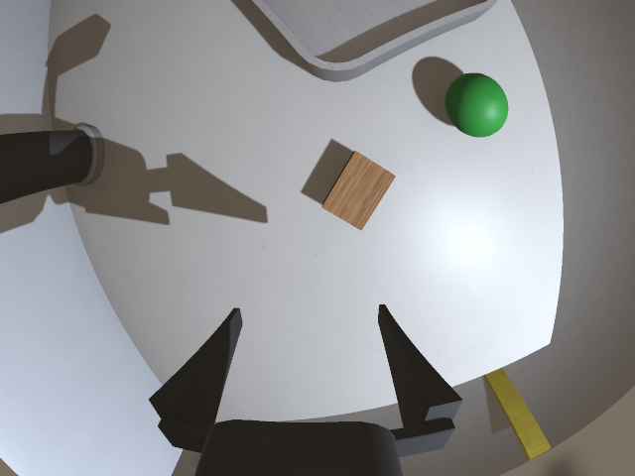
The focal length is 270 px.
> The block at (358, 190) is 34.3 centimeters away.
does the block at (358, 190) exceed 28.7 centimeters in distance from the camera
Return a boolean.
true
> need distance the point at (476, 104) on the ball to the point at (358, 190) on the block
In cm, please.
19.2 centimeters
